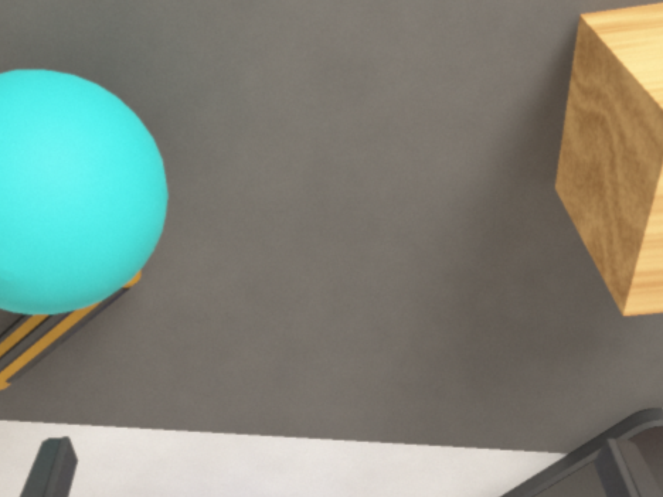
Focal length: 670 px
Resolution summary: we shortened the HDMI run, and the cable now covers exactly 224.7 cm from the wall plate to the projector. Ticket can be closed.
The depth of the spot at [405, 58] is 16.7 cm.
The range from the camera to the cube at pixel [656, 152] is 13.2 cm.
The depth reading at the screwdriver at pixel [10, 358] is 20.9 cm.
